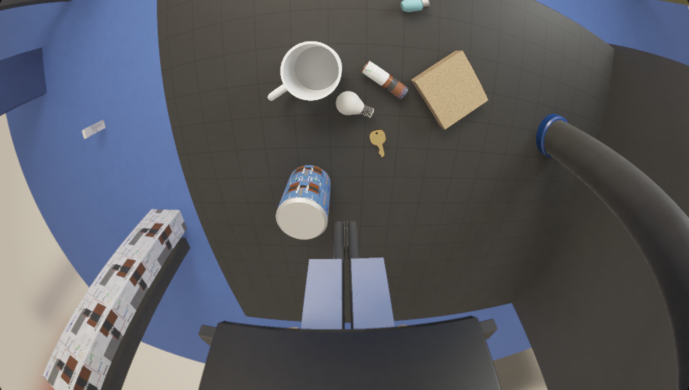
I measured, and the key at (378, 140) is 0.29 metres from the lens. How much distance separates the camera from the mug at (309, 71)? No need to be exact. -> ~0.25 metres
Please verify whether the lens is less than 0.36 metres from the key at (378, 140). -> Yes
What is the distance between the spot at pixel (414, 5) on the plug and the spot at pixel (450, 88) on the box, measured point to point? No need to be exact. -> ~0.1 metres
